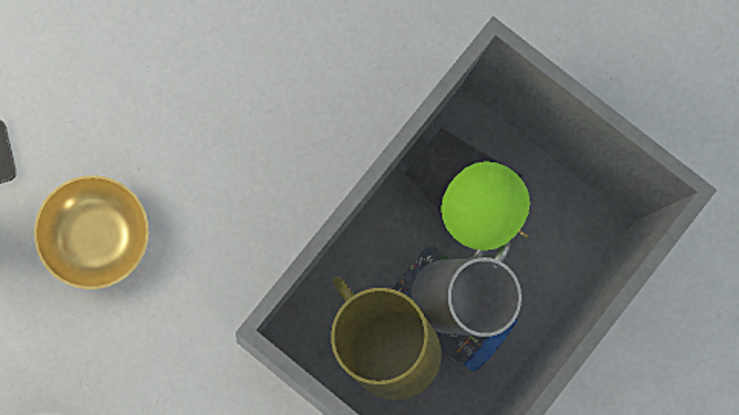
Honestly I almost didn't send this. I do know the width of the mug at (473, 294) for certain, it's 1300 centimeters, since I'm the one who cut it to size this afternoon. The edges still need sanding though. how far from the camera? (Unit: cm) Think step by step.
1300 centimeters can't be right, so I'll go by the picture.
True size ≈ 9.5 cm
Edges: (421, 309), (517, 284)
Apparent size = √((517 - 421)² + (309 - 284)²) = 99 px
Focal length ≈ 1440 px
Distance from the camera = focal length · true size / apparent size = 1440 · 9.5 / 99 = 138.2 cm
